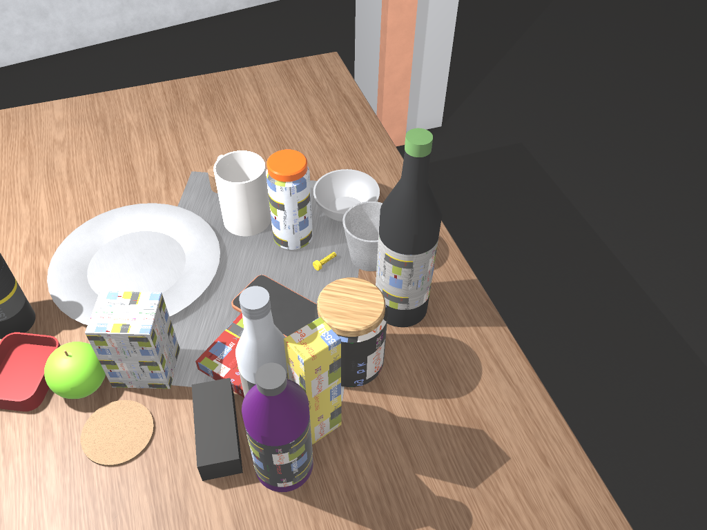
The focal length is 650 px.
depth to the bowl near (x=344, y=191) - 1.086 m
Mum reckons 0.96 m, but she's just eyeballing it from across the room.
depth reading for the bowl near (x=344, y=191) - 1.086 m
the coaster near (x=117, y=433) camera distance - 0.8 m
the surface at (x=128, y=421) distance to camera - 0.81 m
